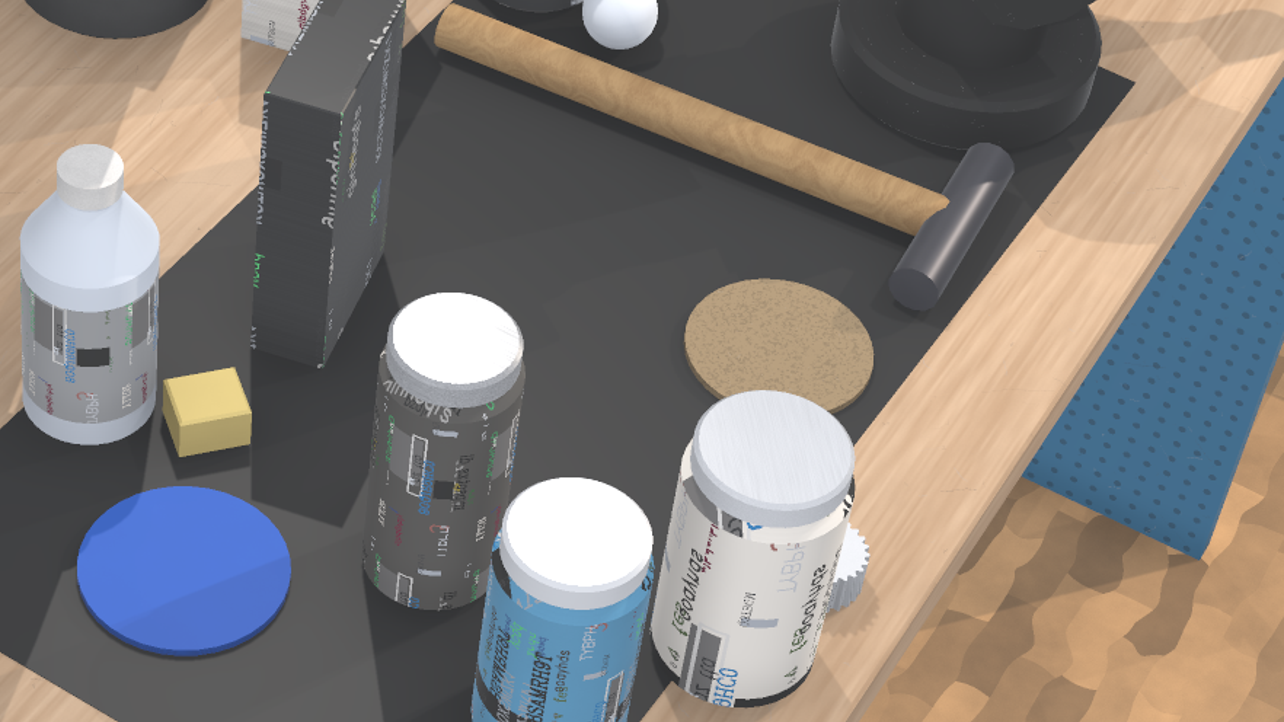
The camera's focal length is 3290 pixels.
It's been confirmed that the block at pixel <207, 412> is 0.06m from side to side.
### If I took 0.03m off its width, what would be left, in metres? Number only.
0.03

